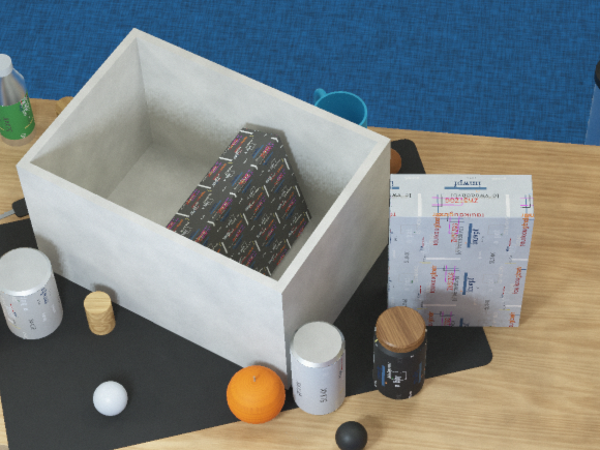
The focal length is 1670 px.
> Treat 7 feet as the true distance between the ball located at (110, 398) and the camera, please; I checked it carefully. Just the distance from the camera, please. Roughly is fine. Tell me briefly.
The camera is 7 feet from the ball located at (110, 398).
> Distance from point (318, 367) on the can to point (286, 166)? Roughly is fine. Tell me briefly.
Straight line: 1 foot.
